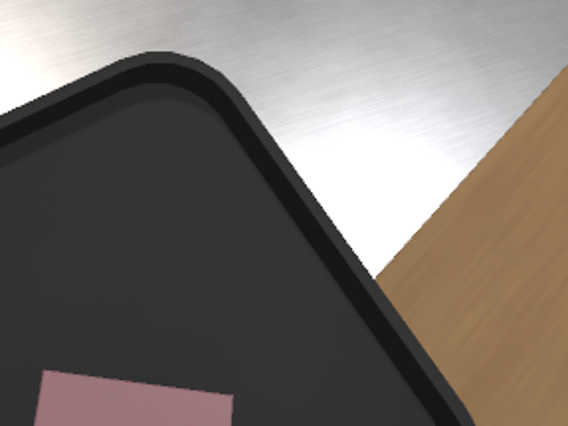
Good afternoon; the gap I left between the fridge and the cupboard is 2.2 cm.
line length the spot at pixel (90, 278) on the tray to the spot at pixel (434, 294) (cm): 15.6
